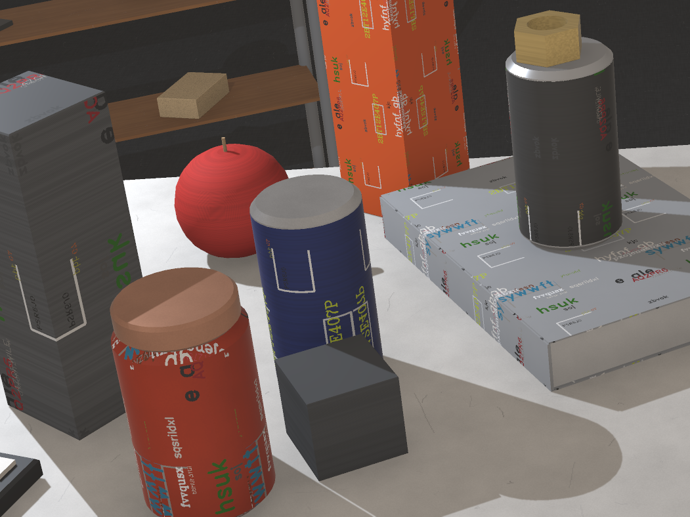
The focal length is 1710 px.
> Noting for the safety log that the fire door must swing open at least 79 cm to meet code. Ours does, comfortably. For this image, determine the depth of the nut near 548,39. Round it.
103 cm
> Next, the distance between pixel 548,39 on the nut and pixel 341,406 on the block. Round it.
26 cm
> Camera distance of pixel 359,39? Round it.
117 cm
